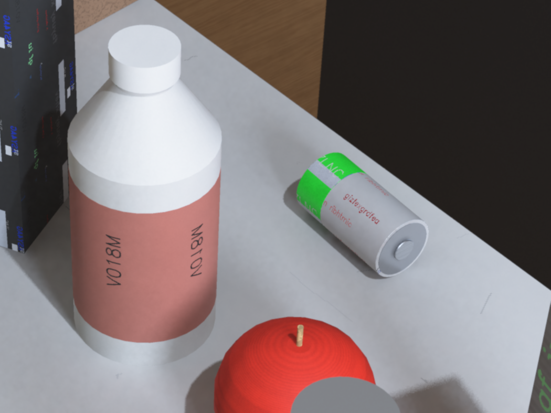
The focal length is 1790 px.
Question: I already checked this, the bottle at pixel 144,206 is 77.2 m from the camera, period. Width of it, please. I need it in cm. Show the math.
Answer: 77.2 m can't be right, so I'll go by the picture.
Distance ≈ 77.2 cm
Edge pixels: (69, 195), (219, 195)
Apparent span = 219 - 69 = 150 px
Actual span = distance * apparent span / focal length = 77.2 * 150 / 1790 = 6.5 cm
